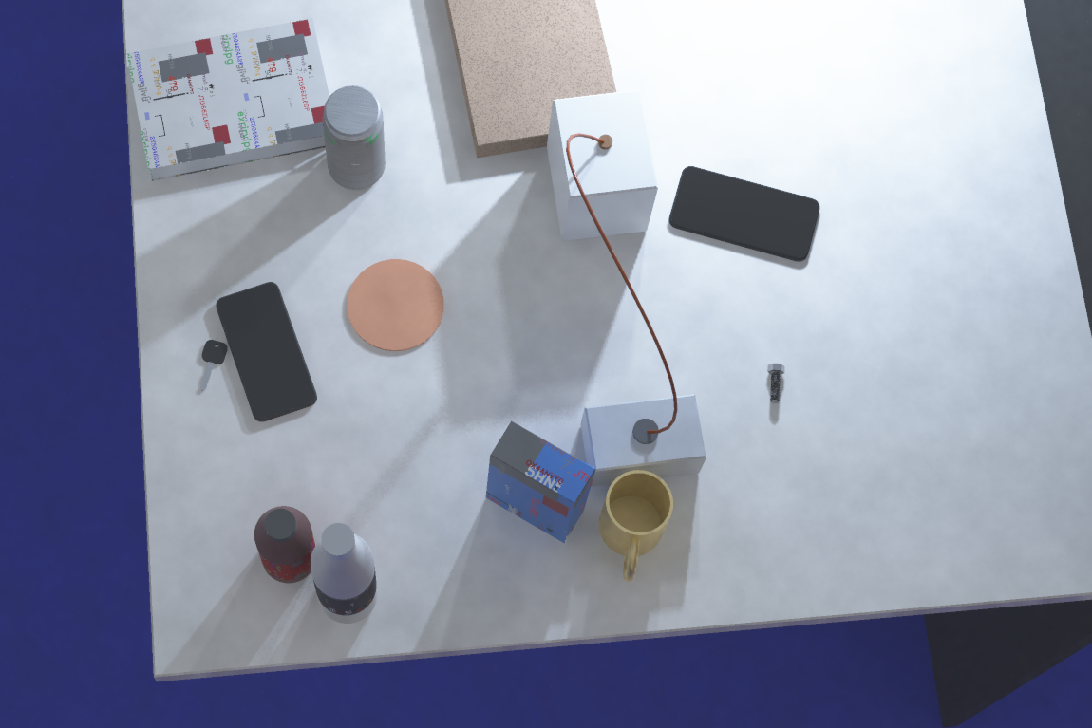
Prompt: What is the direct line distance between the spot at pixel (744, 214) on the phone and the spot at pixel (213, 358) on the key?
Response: 0.58 meters.

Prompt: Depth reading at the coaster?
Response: 2.14 meters.

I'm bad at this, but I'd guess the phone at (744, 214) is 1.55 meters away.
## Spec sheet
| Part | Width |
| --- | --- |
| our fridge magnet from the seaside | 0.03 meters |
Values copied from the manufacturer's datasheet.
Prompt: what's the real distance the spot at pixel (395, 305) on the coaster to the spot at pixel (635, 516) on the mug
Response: 0.33 meters.

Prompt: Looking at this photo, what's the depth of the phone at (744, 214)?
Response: 2.17 meters.

